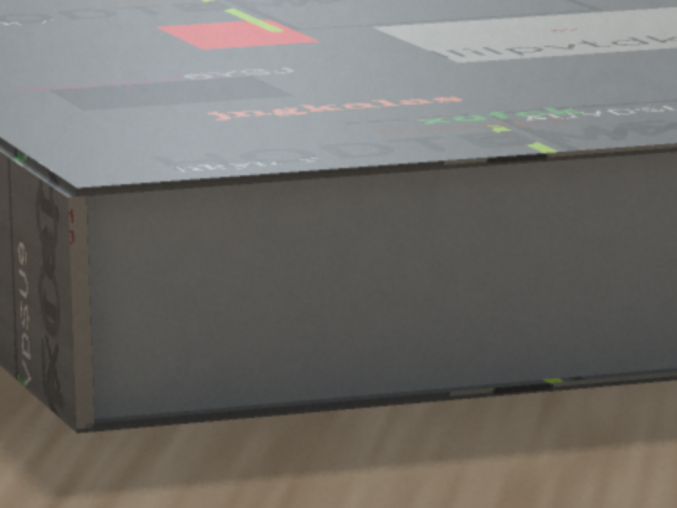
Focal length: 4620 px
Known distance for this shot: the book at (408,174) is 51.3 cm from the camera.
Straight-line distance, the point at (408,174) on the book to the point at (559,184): 1.8 cm.
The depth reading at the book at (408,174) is 51.3 cm.
